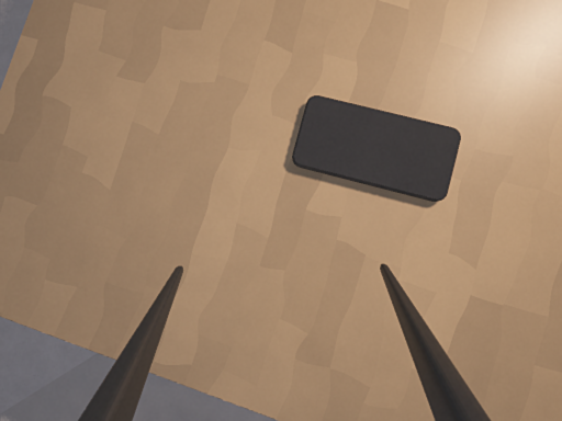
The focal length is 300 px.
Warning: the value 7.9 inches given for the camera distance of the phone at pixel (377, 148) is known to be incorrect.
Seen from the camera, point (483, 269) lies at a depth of 10.7 inches.
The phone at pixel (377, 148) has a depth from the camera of 10.8 inches.
